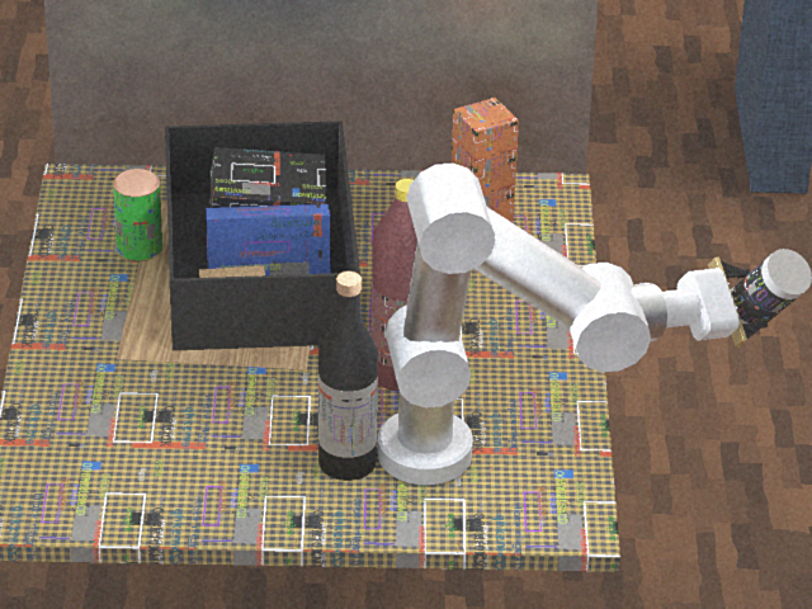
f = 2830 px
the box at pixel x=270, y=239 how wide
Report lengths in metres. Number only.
0.1
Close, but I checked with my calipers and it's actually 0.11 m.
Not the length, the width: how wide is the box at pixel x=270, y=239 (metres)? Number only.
0.11
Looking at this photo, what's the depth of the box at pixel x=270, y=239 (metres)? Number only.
4.52
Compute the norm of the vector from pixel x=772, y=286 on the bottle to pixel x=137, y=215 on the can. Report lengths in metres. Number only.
1.08
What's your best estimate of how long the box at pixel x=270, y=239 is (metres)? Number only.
0.19
